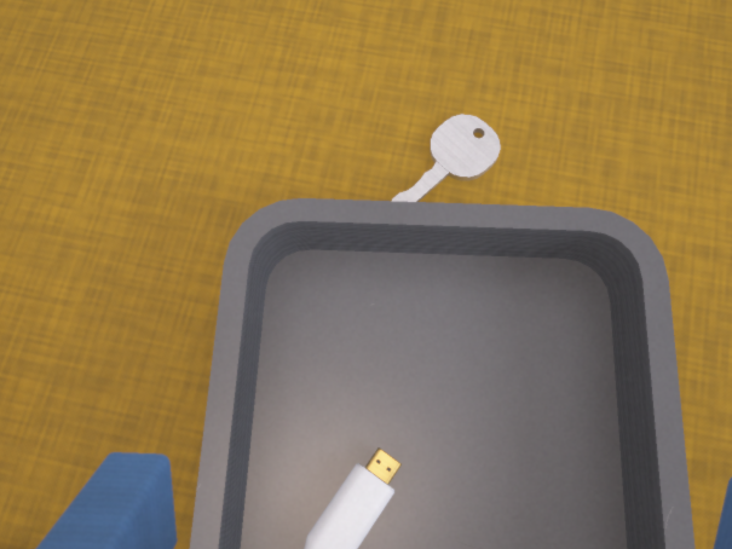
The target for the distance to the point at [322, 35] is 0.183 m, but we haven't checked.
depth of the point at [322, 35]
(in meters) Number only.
0.227
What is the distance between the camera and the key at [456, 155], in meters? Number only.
0.208
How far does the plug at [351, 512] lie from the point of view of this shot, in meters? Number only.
0.168
